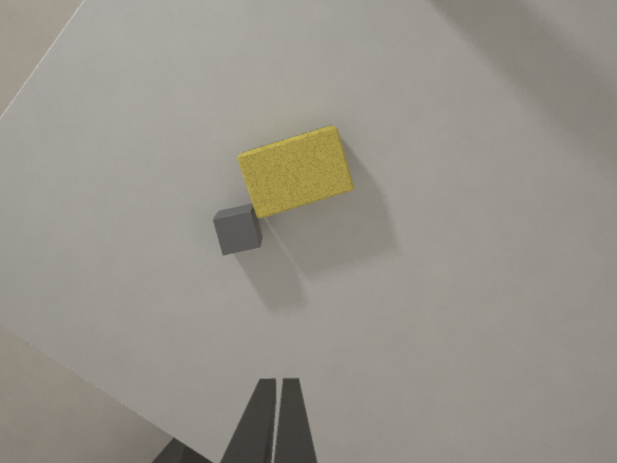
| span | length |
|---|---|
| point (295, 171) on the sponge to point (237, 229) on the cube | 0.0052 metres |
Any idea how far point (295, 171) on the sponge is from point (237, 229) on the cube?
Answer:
About 0.079 metres, going by the photo. Is 0.0052 metres a typo?
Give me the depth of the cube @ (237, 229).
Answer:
0.437 metres
